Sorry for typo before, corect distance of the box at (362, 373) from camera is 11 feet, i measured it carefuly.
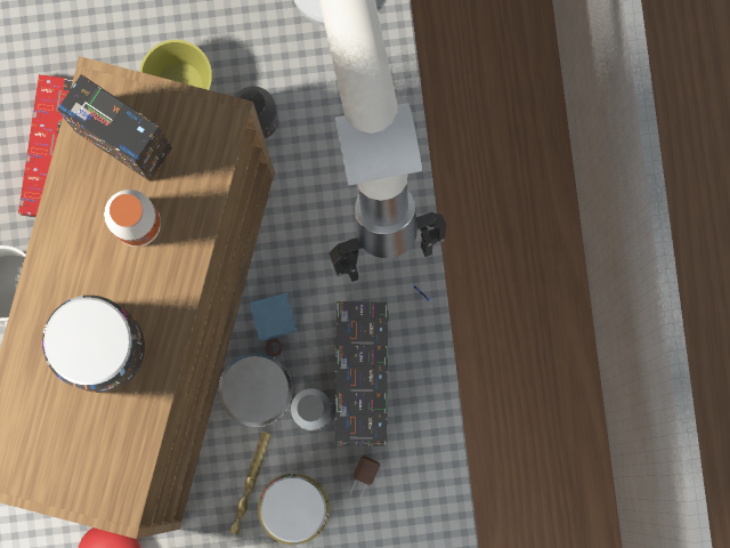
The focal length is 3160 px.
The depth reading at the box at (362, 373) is 11 feet.
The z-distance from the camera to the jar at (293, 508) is 11 feet.
